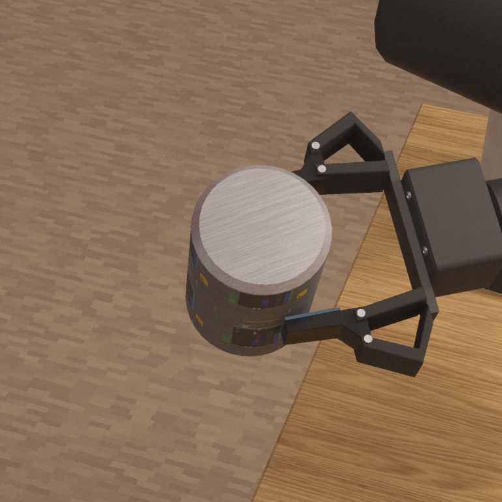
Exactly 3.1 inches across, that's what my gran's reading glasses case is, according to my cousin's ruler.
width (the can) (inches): 2.8
